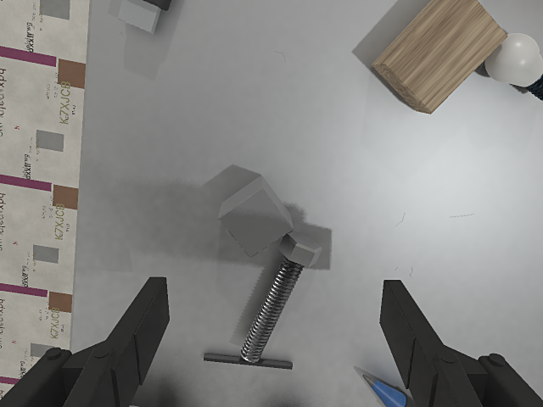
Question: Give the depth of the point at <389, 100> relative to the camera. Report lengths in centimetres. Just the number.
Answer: 20.3

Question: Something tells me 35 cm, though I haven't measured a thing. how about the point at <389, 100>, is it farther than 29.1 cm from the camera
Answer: no

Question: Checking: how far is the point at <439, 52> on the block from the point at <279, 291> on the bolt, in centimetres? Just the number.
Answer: 13.5

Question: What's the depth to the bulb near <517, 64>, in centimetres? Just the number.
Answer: 17.9

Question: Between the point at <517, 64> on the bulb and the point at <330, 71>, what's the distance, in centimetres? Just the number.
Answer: 8.1

